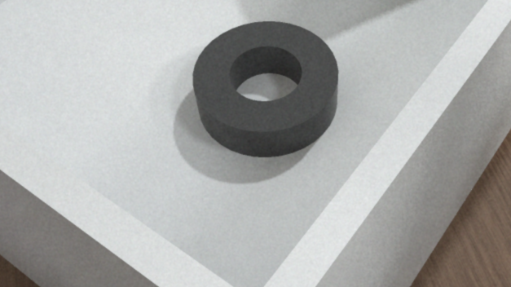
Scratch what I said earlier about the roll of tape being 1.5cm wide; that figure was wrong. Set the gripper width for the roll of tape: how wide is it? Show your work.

Depth ≈ 29.5 cm
Opposite edges: (194, 89), (337, 89)
Span in the image = 337 − 194 = 143 px
Focal length ≈ 680 px
True span = depth × span in the image ÷ focal length = 29.5 × 143 ÷ 680 = 6.2 cm
